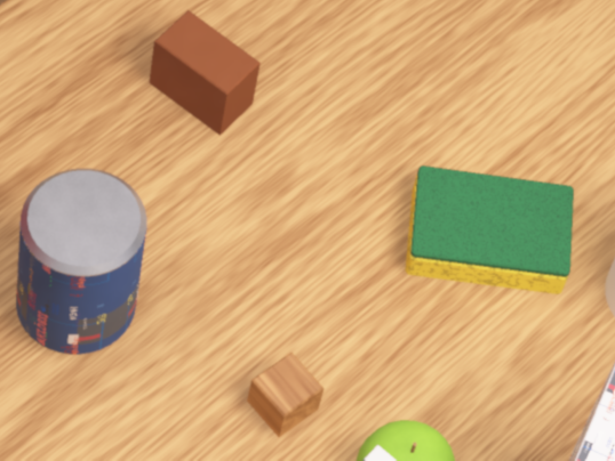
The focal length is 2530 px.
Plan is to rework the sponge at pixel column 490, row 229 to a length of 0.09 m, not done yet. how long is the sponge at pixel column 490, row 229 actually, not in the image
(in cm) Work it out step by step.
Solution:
Depth ~ 165.7 cm
Edges: (409, 219), (570, 240)
Size in pixels = sqrt((570 - 409)**2 + (240 - 219)**2) = 162 px
Physical size = depth * size in pixels / focal length = 165.7 * 162 / 2530 = 10.6 cm
